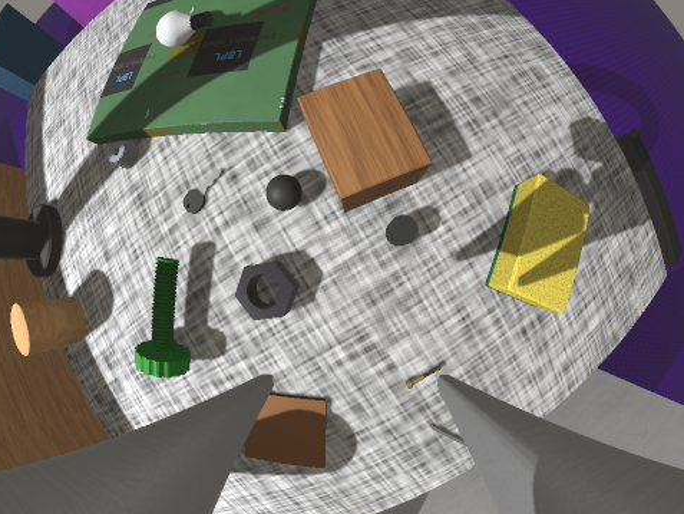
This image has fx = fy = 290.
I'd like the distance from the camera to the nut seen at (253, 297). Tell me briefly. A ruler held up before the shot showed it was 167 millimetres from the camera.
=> 167 millimetres.
